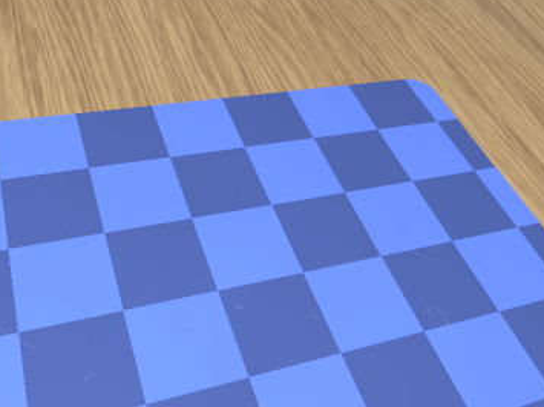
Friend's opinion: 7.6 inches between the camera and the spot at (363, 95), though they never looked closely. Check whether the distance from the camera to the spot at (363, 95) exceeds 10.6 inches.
Yes.
